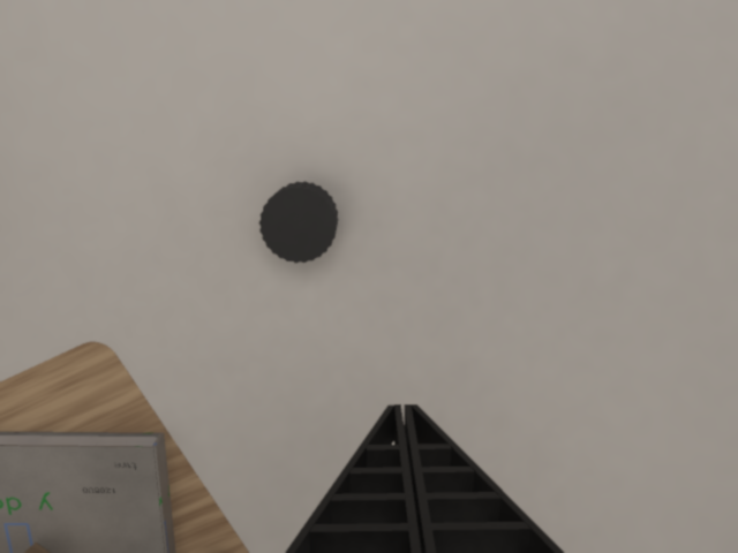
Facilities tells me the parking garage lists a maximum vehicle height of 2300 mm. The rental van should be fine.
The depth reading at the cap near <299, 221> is 228 mm.
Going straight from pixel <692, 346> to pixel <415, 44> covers 219 mm.
